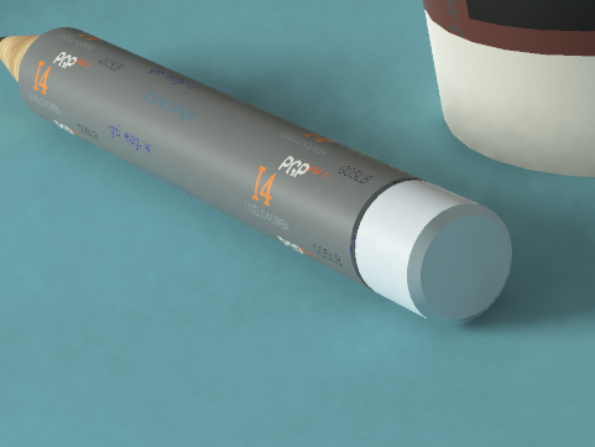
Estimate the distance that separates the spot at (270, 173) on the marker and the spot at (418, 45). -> Around 0.07m.
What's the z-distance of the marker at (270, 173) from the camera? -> Around 0.27m.
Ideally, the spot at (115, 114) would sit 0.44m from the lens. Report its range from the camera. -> Around 0.3m.
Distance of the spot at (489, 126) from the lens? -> Around 0.29m.
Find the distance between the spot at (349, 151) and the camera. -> Around 0.27m.
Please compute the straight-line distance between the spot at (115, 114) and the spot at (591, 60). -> Around 0.06m.
